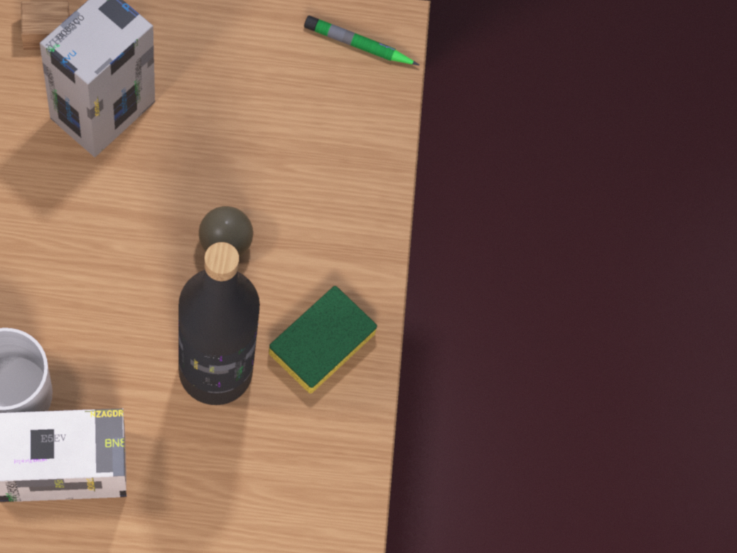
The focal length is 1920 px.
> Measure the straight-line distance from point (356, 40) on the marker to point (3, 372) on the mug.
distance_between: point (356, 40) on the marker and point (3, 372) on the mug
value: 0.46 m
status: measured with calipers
0.46 m
